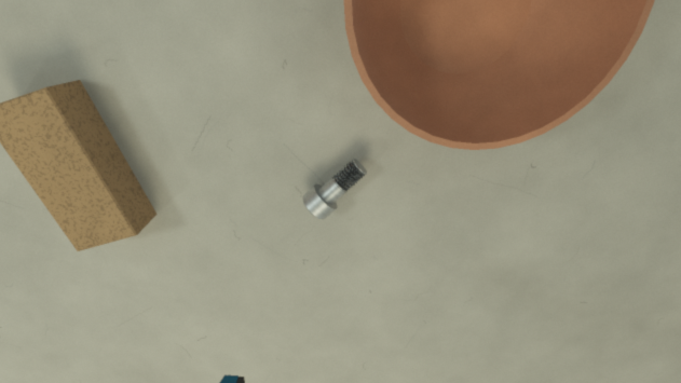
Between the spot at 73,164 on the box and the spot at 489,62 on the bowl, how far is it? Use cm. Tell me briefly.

Around 21.4 centimeters, point to point.

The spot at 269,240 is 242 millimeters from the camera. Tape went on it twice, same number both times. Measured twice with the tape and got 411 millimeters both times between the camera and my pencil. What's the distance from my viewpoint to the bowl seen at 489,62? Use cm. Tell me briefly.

Depth: 19.2 centimeters.

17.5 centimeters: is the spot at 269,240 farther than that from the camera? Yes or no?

yes

